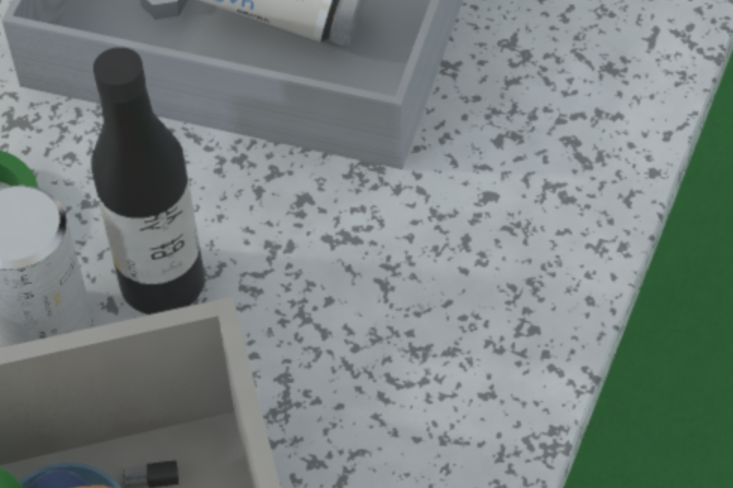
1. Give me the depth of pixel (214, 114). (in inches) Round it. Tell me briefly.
The camera is separated from pixel (214, 114) by 56 in.
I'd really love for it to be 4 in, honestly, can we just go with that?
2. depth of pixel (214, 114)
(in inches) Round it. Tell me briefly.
Pixel (214, 114) is at a depth of 56 in.
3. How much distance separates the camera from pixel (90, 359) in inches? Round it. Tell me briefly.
The depth at pixel (90, 359) is 48 in.
